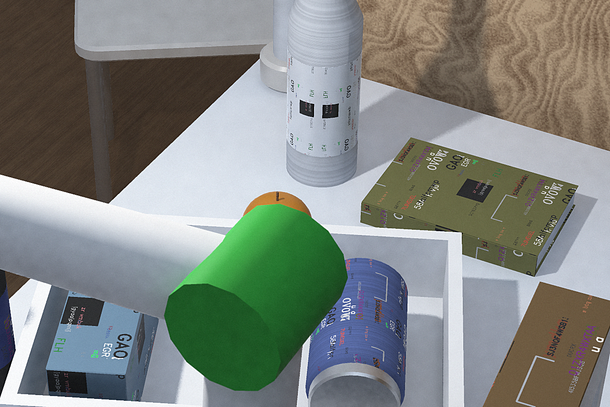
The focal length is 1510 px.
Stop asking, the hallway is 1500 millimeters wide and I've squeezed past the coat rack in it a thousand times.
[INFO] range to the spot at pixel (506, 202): 1535 millimeters
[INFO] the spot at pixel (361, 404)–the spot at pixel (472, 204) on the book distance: 333 millimeters
